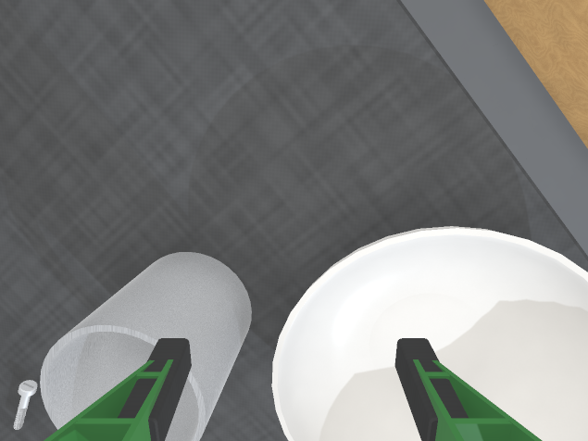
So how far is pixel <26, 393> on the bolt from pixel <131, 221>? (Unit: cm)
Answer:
about 15.7 centimeters
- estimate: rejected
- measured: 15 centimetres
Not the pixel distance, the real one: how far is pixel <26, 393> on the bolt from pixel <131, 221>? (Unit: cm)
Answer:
15 centimeters
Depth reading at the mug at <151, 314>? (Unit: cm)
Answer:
about 17.5 centimeters
